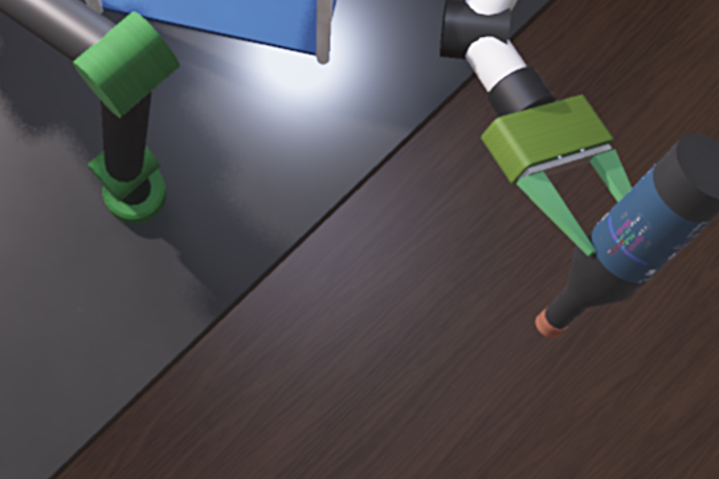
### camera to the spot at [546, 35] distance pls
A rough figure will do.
272 cm.

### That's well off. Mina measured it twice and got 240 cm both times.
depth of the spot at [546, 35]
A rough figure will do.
240 cm.

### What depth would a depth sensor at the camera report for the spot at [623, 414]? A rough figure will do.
230 cm.

